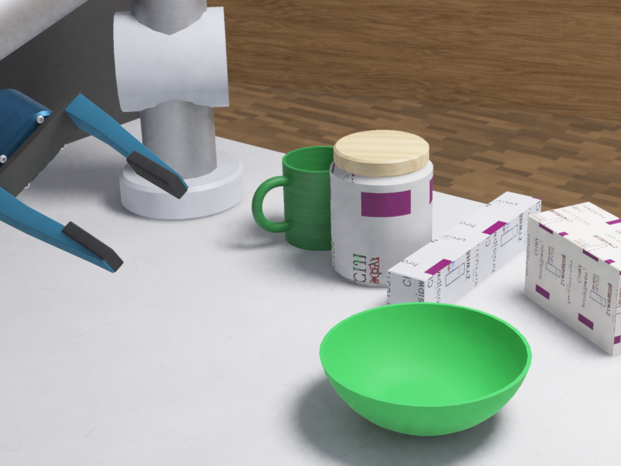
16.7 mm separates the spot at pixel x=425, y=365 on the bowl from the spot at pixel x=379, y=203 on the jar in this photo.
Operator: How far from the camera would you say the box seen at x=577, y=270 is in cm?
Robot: About 93.4 cm
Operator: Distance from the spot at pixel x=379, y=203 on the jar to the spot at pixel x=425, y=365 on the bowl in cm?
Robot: I think there's been a mix-up: it looks like 16.7 cm, not 16.7 mm.
